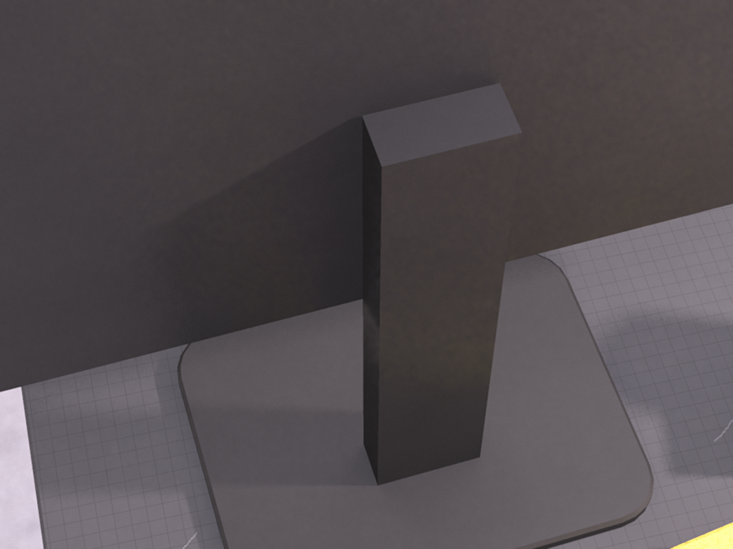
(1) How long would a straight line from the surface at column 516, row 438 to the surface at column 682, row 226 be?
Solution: Roughly 6.9 inches.
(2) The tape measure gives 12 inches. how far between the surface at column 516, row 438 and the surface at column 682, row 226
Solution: It comes to 12 inches.
